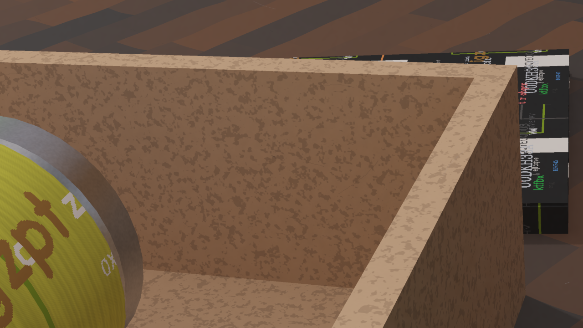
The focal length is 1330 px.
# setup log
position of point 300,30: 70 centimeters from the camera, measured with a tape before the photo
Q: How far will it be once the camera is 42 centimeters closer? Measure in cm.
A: That comes to 28 centimeters.
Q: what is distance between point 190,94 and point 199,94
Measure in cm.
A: It comes to 0.3 centimeters.
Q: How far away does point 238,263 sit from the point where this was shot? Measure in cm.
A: The camera is 46.6 centimeters from point 238,263.
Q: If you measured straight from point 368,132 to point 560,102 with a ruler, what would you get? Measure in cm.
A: 15.6 centimeters
